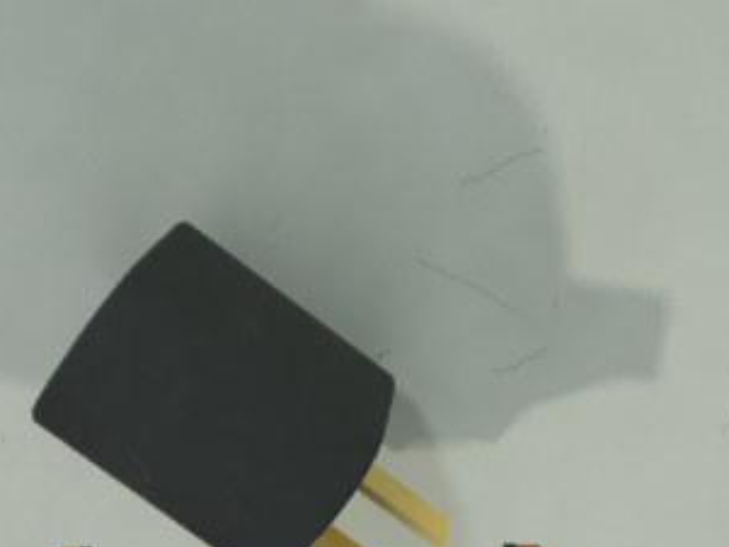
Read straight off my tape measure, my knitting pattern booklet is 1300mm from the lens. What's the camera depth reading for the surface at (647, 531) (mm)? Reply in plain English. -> Roughly 157mm.
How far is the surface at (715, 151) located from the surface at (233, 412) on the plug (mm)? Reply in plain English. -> It's about 74mm.
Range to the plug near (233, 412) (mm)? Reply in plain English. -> 118mm from the camera.
